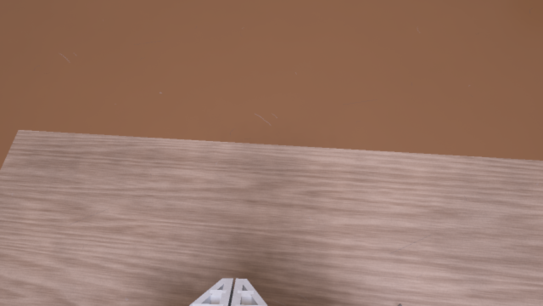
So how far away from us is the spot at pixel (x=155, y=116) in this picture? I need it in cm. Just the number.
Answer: 26.1
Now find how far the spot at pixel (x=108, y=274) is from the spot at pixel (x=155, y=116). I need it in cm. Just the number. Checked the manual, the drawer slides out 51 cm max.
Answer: 10.8
